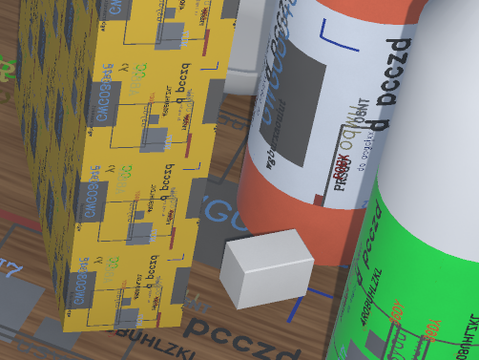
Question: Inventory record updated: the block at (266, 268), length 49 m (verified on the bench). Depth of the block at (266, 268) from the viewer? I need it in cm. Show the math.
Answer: 49 m can't be right, so I'll go by the picture.
Real span ≈ 4.9 cm
Edges: (219, 278), (313, 259)
Apparent span = √((313 − 219)² + (278 − 259)²) = 96 px
Focal length ≈ 1850 px
Distance from the camera = focal length × real span / apparent span = 1850 × 4.9 / 96 = 94.4 cm
